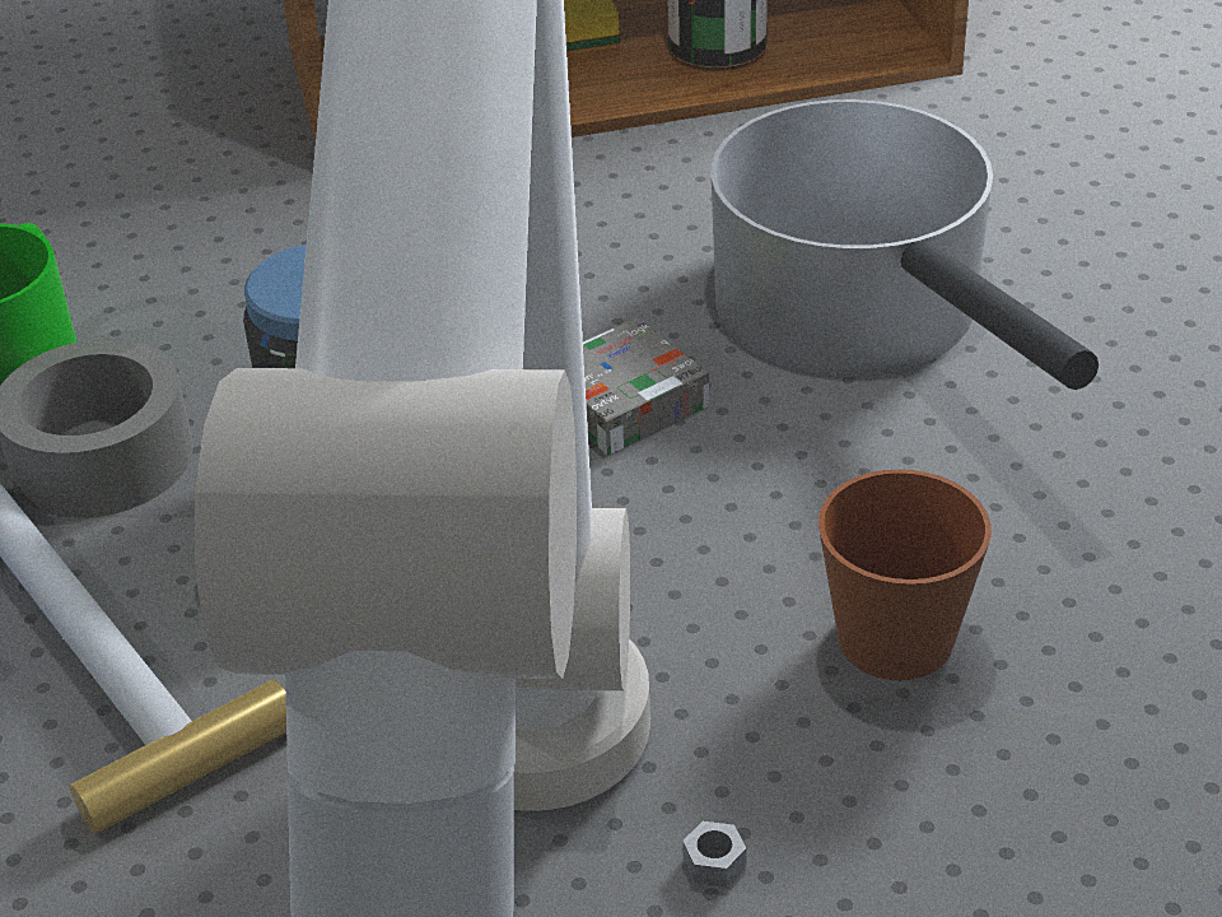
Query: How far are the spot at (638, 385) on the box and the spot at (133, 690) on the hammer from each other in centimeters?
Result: 34.6 cm
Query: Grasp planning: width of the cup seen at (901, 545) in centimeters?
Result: 7.6 cm
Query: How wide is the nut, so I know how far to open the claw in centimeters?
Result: 2.8 cm
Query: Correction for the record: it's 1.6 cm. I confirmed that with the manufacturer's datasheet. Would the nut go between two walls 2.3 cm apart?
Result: yep
